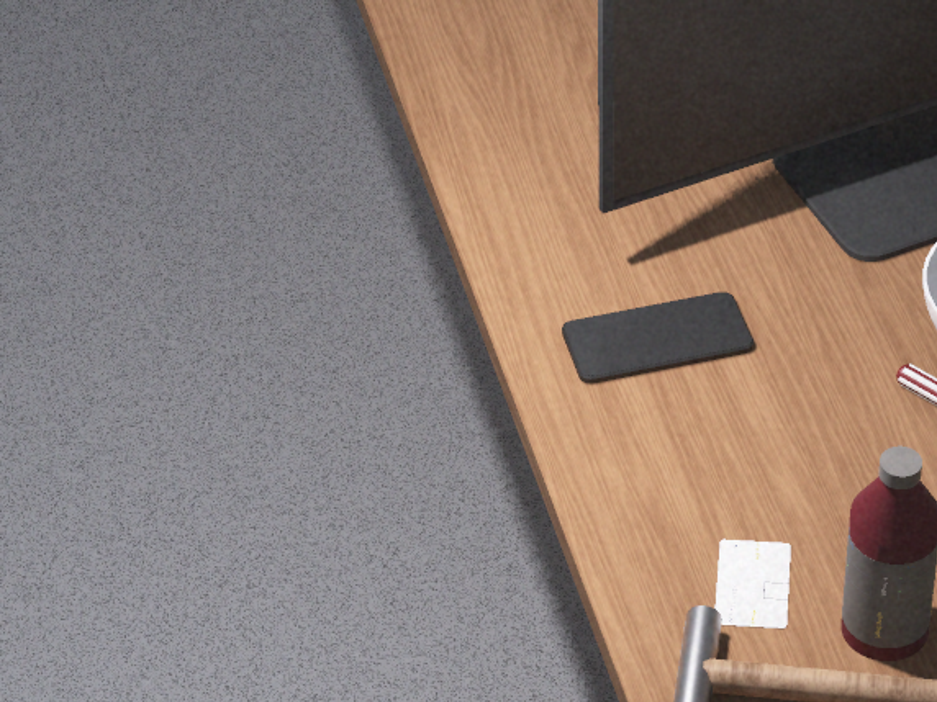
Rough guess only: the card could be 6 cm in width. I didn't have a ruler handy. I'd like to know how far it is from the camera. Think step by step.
Real size ≈ 5.2 cm
Opposite edges: (718, 582), (787, 586)
Apparent size = sqrt((787 - 718)^2 + (586 - 582)^2) = 69 px
Focal length ≈ 3060 px
Depth = focal length * real size / apparent size = 3060 * 5.2 / 69 = 230.6 cm
